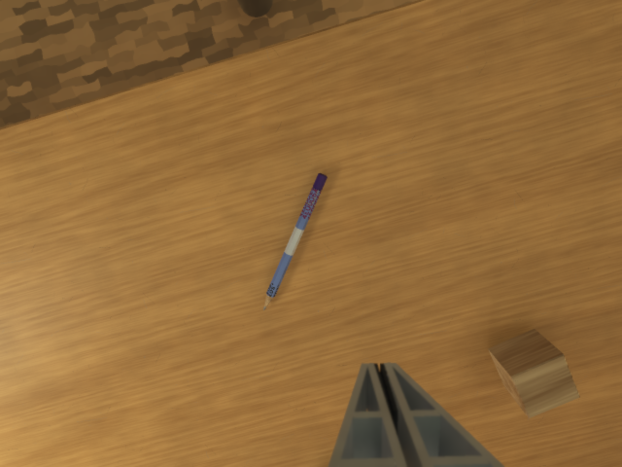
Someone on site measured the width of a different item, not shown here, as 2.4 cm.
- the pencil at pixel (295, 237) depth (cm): 37
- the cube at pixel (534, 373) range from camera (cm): 36
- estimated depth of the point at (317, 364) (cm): 41.1
